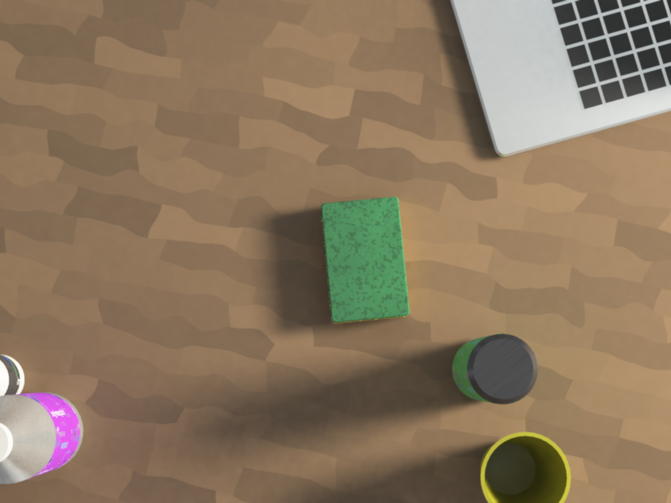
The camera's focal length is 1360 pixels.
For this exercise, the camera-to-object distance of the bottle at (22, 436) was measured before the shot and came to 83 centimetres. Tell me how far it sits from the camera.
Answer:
83 centimetres from the camera.
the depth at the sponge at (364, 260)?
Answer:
Depth: 95 centimetres.
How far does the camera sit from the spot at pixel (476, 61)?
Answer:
That's 98 centimetres.
